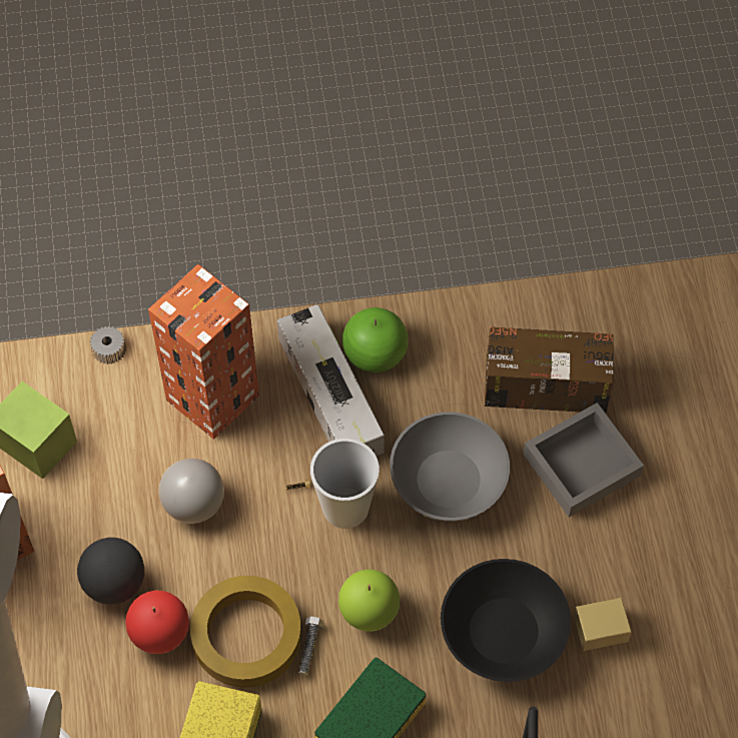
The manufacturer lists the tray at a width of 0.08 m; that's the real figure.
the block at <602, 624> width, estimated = 0.04 m
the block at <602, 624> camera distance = 1.56 m
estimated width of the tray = 0.08 m
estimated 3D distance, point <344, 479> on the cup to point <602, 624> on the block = 0.25 m
